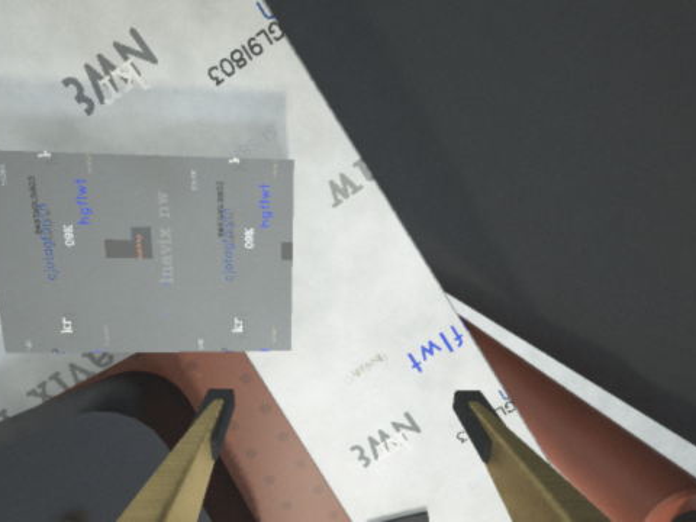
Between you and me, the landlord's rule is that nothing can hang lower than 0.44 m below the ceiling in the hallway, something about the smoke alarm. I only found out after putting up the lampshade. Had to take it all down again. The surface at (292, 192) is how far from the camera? Roughly 0.203 m
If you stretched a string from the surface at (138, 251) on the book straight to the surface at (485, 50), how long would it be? Roughly 0.31 m
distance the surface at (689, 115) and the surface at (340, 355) Roughly 0.253 m
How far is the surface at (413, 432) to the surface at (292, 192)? Roughly 0.23 m
